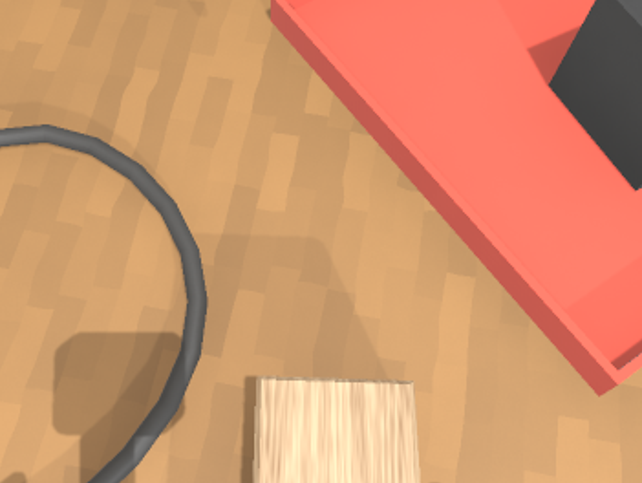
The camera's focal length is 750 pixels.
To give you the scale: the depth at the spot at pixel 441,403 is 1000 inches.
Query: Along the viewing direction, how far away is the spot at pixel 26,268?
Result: 9.3 inches
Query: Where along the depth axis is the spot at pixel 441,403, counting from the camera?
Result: It looks closer to 8.9 inches, so I'd double-check that 1000 inches.
